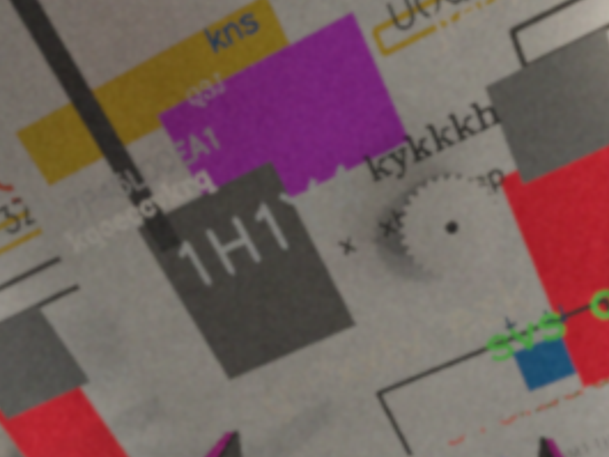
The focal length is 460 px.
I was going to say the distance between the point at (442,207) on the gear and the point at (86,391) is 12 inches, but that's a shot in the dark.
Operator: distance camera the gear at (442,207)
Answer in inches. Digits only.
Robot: 8.7
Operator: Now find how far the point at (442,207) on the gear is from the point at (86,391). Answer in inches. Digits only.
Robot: 9.6
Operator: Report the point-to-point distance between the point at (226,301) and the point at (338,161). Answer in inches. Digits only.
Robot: 4.1
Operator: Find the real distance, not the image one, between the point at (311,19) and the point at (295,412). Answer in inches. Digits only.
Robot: 8.6
